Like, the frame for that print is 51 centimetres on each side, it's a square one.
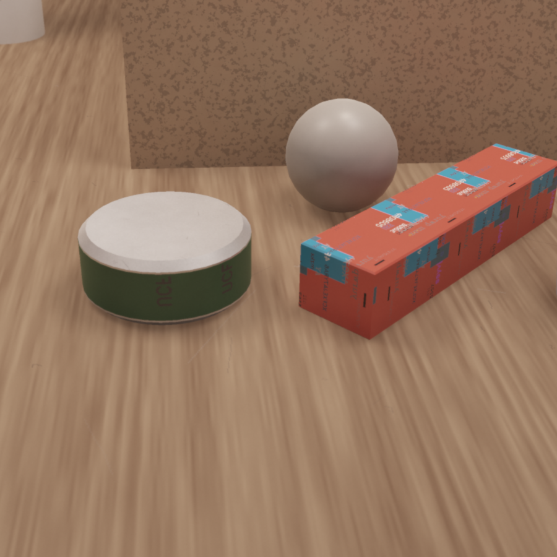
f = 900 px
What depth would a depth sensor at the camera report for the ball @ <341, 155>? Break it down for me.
Actual span ≈ 6.4 cm
Opposite edges: (286, 155), (397, 155)
Span in pixels = 397 - 286 = 111 px
Depth = focal length · actual span / span in pixels = 900 · 6.4 / 111 = 51.9 cm
